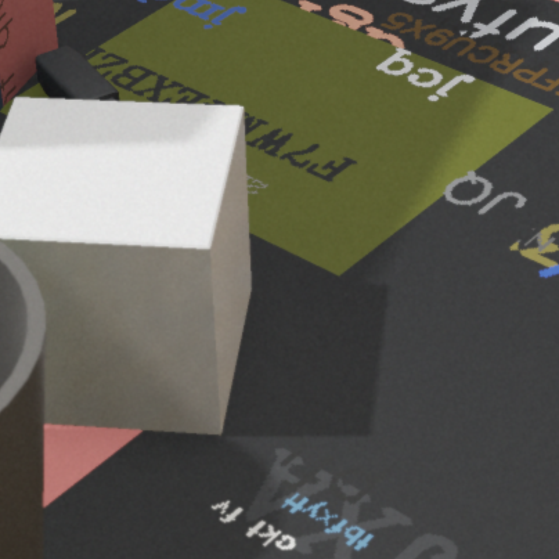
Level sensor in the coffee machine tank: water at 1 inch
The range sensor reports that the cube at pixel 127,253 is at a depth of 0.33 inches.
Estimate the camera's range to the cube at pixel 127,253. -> I think there's been a mix-up: it looks like 16.9 inches, not 0.33 inches.
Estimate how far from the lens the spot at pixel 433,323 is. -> 19.3 inches
